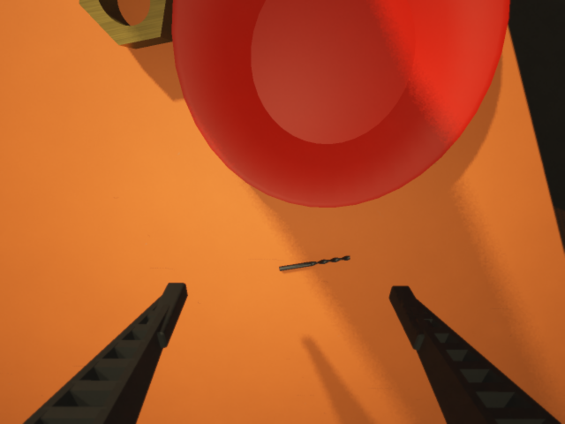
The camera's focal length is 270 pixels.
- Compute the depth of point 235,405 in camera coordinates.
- 10.4 in
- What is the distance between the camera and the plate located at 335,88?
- 5.5 in
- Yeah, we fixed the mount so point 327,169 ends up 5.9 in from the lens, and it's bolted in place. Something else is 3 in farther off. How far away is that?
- 8.9 in
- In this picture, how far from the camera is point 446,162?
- 6.4 in
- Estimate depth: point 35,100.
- 5.5 in
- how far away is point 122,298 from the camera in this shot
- 7.8 in
